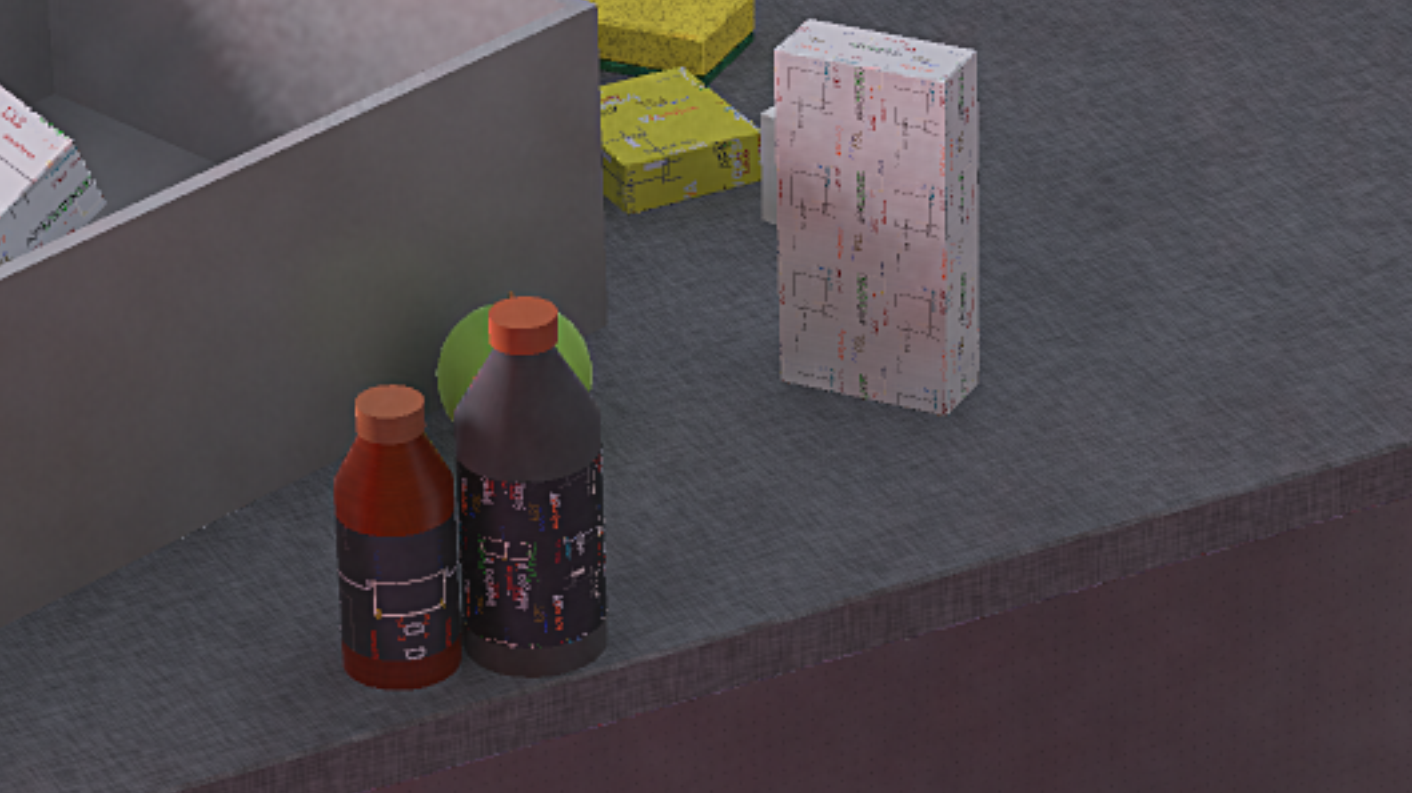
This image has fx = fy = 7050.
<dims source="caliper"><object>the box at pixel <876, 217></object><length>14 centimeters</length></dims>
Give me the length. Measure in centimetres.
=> 14
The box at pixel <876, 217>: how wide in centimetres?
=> 7
